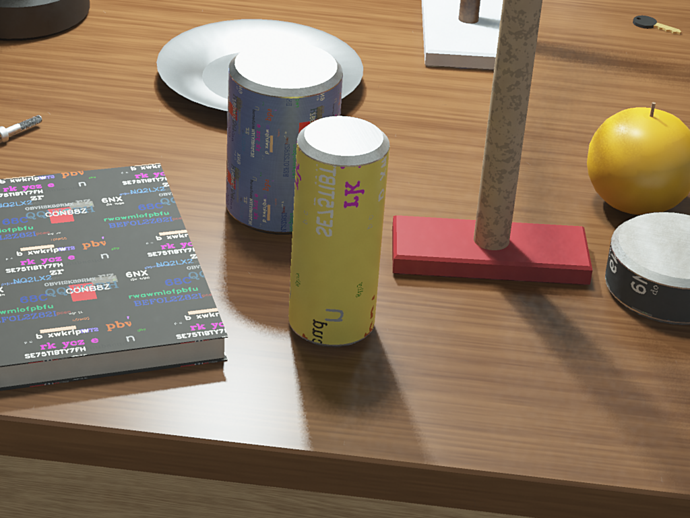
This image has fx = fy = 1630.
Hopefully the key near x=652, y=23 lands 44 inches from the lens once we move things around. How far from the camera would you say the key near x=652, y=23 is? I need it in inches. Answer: 54.5 inches
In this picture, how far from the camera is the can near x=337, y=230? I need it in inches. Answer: 36.7 inches
